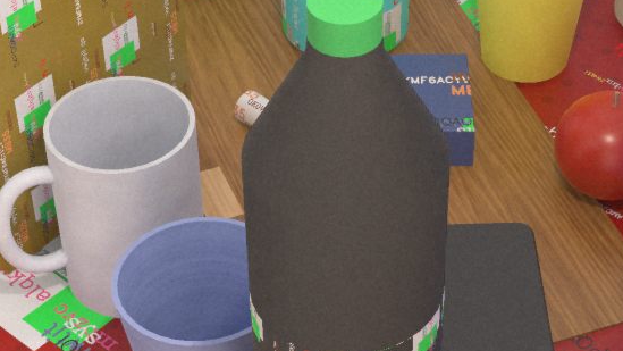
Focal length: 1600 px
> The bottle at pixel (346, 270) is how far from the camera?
25.9 inches
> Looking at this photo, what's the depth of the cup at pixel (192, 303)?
34.6 inches
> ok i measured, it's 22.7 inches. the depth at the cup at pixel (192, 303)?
22.7 inches
